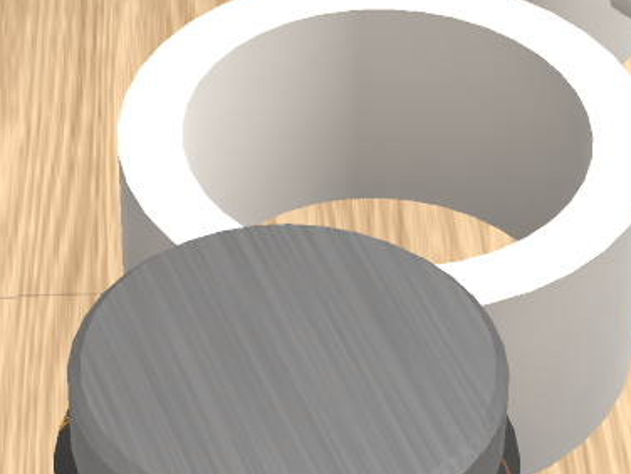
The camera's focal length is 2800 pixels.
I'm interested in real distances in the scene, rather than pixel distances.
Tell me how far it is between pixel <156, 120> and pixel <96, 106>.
roughly 8.2 centimetres
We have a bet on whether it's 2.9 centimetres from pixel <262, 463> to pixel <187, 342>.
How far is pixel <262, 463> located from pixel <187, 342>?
Approximately 2.7 centimetres.
